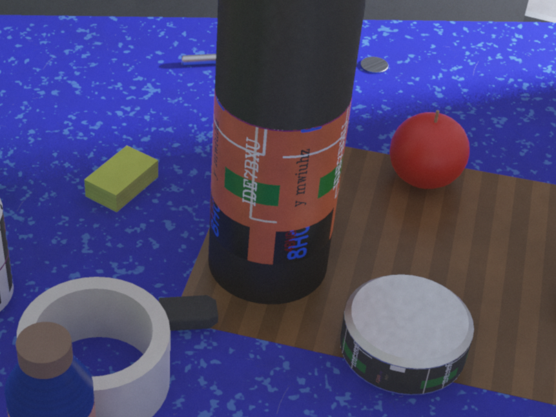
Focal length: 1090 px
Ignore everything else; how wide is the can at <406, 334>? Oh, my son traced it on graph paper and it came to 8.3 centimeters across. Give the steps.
Real size ≈ 8.3 cm, as given
So the width is 8.3 cm.
